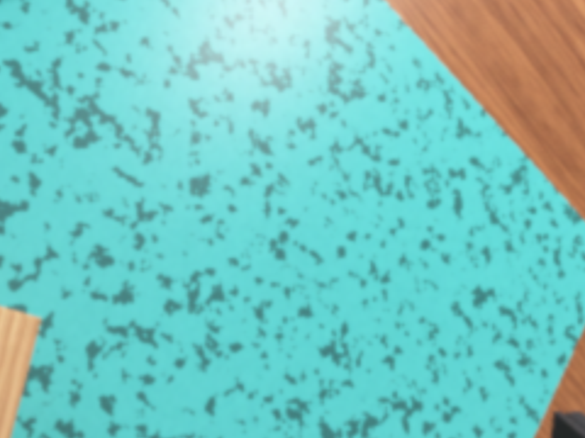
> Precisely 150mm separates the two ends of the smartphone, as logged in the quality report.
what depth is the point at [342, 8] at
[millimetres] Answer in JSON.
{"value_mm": 343}
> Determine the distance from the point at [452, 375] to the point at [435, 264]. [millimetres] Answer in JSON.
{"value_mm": 48}
